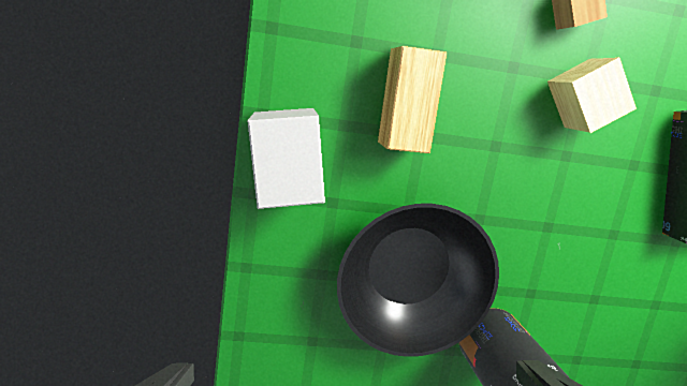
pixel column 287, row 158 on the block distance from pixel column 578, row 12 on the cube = 22 centimeters
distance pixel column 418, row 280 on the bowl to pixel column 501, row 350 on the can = 8 centimeters
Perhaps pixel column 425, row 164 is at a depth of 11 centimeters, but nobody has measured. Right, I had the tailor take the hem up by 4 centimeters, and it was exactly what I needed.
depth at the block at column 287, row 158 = 29 centimeters
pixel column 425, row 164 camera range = 36 centimeters
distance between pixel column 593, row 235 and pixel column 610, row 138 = 8 centimeters
